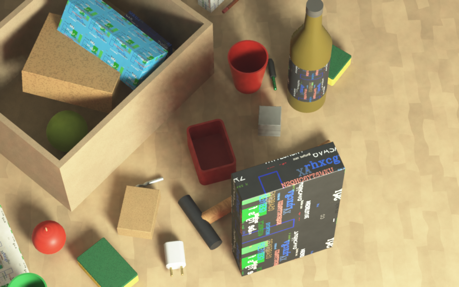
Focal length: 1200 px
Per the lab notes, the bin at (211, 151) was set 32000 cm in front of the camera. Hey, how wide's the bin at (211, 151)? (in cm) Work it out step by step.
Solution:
32000 cm can't be right, so I'll go by the picture.
Depth ≈ 222.5 cm
Endpoints: (192, 158), (231, 145)
Span in pixels = √((231 − 192)² + (158 − 145)²) = 41 px
True span = depth × span in pixels / focal length = 222.5 × 41 / 1200 = 7.6 cm
